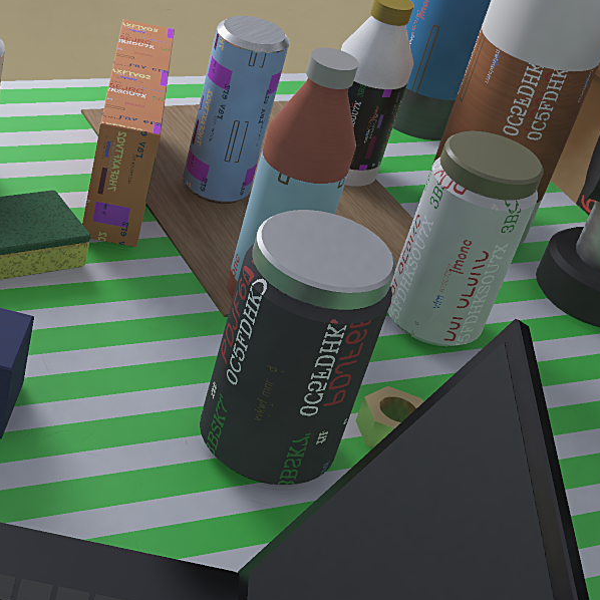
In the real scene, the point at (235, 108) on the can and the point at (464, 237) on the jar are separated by 20 cm, point to point.
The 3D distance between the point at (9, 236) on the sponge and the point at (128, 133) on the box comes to 10.6 cm.
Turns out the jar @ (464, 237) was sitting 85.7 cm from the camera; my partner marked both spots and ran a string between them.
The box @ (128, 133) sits 89.6 cm from the camera.
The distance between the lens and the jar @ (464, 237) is 85.7 cm.
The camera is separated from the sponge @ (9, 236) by 88.9 cm.
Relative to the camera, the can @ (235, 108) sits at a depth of 96.4 cm.
